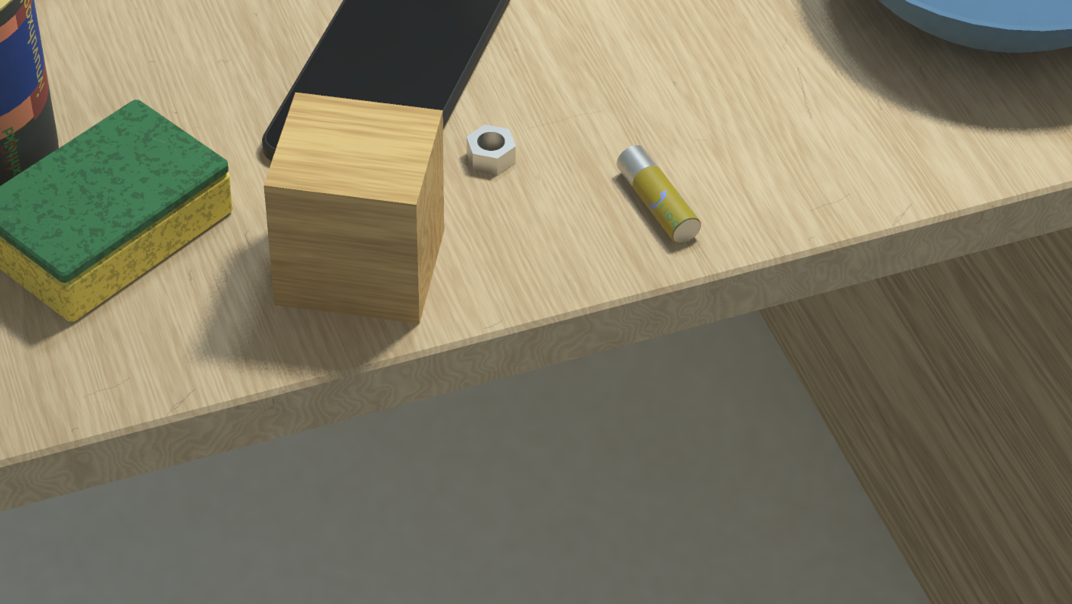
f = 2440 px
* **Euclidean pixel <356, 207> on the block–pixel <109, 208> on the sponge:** 0.113 m.
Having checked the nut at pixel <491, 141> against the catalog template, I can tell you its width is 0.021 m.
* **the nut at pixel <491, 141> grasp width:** 0.021 m.
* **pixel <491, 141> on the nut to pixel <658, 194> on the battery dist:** 0.082 m.
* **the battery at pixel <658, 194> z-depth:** 1.024 m.
